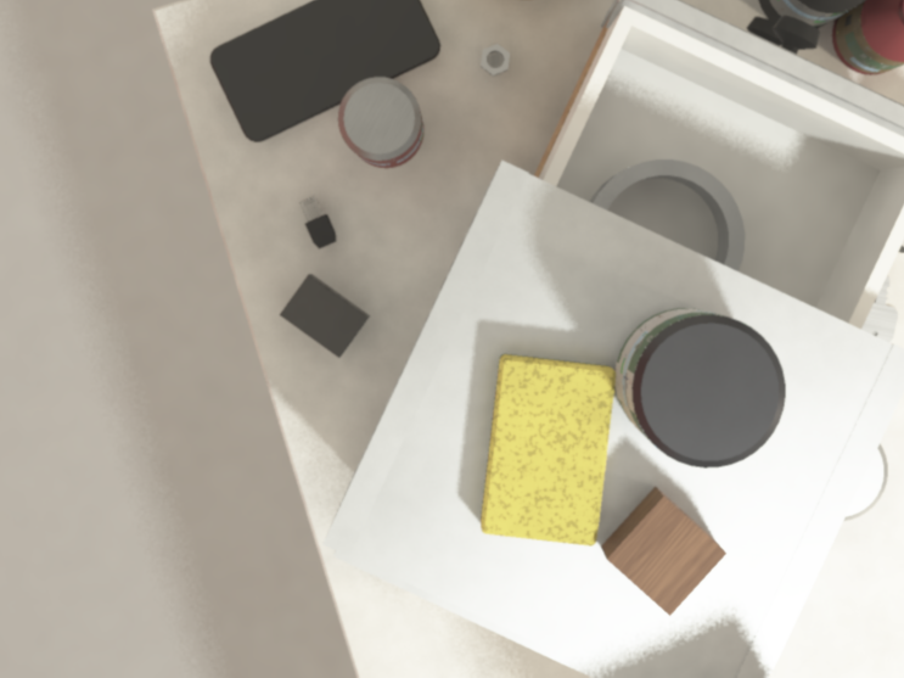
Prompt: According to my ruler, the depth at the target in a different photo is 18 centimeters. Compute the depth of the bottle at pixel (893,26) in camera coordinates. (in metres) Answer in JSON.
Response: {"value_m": 1.25}

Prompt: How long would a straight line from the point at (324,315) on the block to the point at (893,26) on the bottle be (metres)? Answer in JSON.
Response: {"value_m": 0.42}

